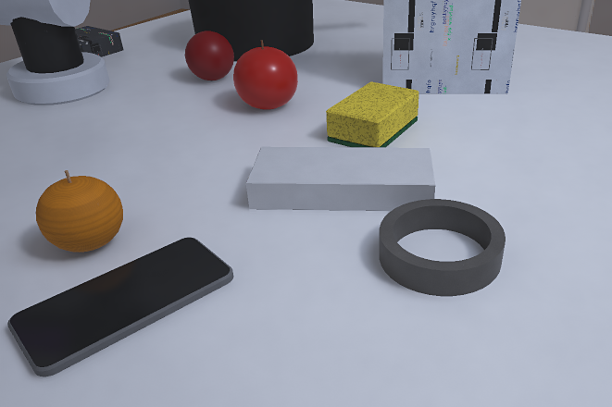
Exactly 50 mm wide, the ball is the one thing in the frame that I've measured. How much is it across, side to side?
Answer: 50 mm
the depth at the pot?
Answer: 643 mm
